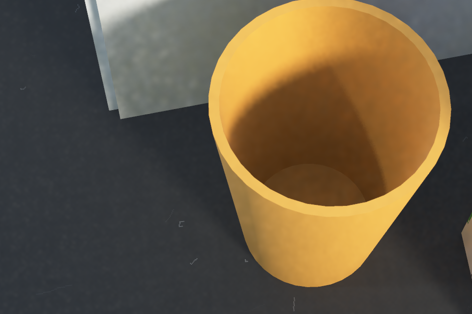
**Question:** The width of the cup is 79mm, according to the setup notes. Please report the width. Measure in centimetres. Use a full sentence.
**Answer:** Width-wise, the cup comes in at 7.9 centimeters.

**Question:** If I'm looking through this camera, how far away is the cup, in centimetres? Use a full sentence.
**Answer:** The cup is at a depth of 49.6 centimeters.

